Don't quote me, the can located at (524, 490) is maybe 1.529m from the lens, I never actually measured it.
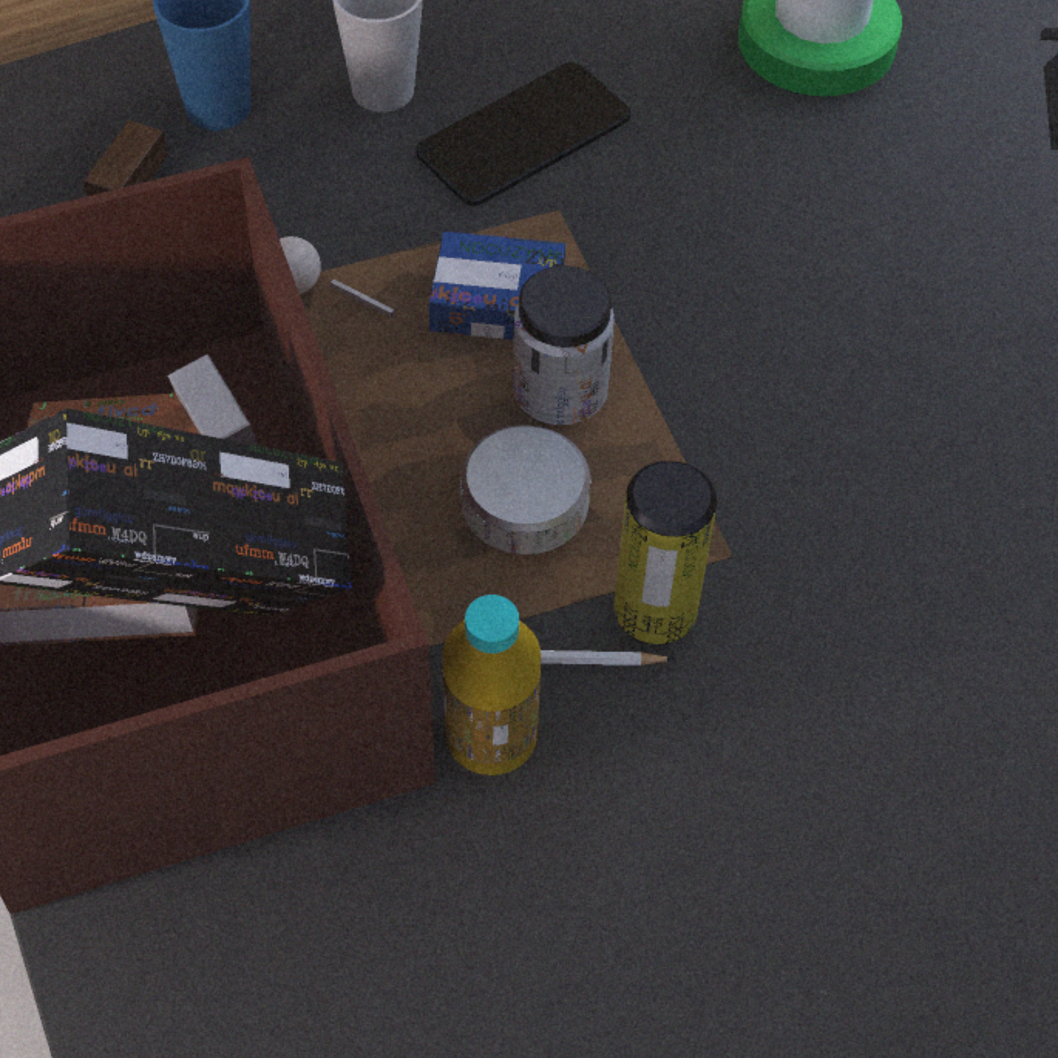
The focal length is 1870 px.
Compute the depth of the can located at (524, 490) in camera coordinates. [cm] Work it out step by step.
True span: about 8.3 cm
Edge pixels: (461, 489), (589, 489)
Span in the image = 589 - 461 = 128 px
Depth = focal length * true span / span in the image = 1870 * 8.3 / 128 = 121.3 cm
